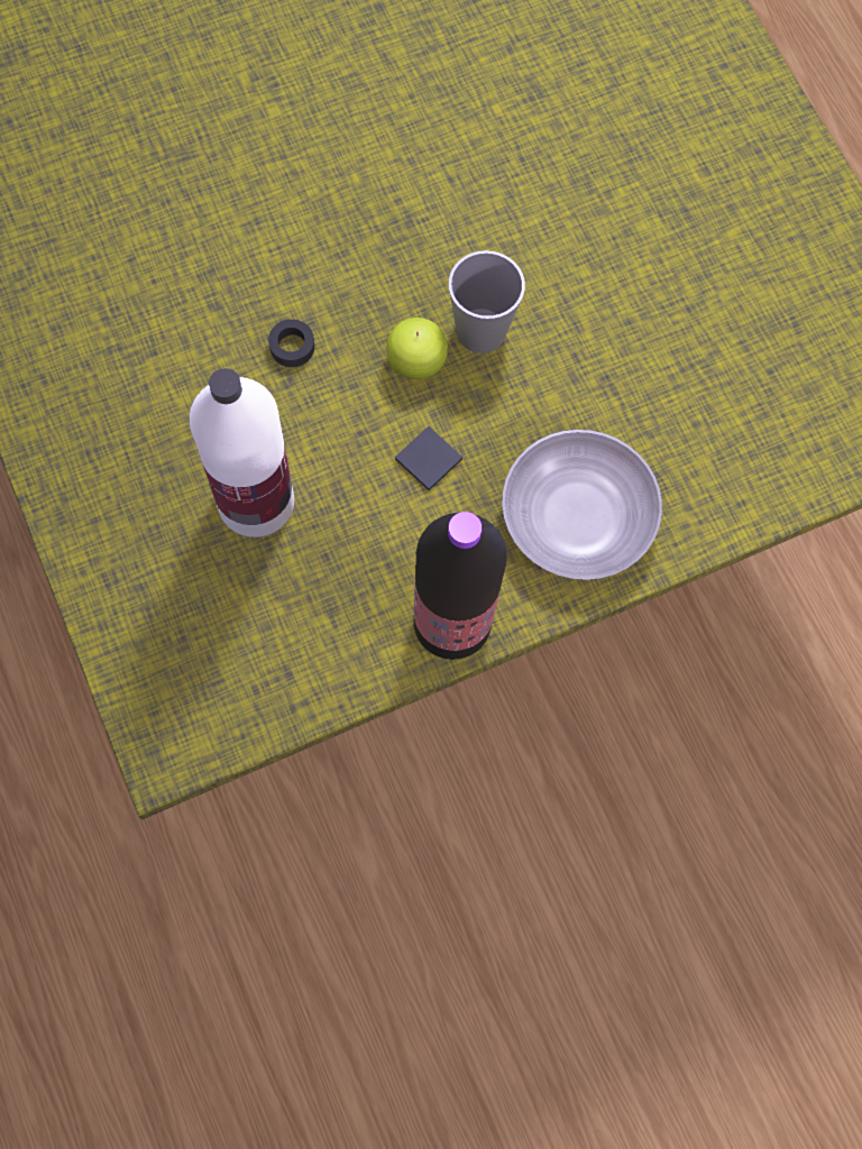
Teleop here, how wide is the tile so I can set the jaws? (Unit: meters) 0.06 m
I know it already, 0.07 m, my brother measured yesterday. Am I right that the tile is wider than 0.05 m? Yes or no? yes
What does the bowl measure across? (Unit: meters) 0.22 m
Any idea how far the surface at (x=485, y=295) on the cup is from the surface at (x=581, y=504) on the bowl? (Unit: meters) 0.35 m
